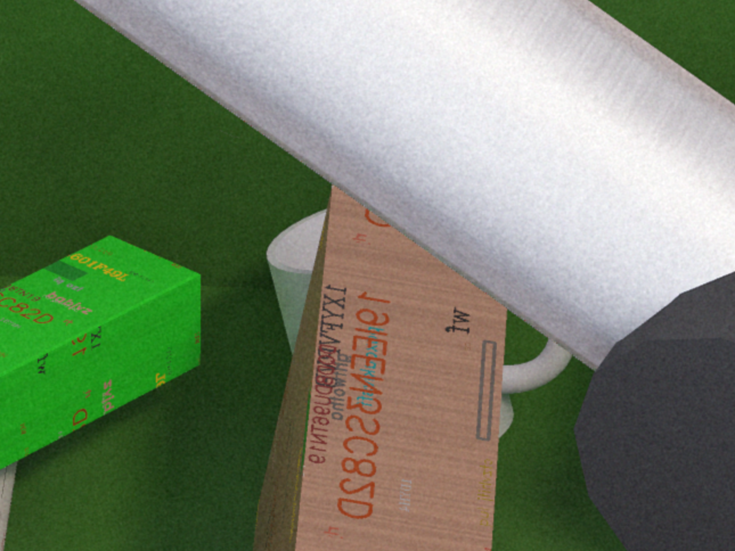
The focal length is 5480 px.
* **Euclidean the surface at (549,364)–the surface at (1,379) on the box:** 0.2m
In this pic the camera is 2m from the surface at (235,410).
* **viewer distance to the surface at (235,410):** 2m
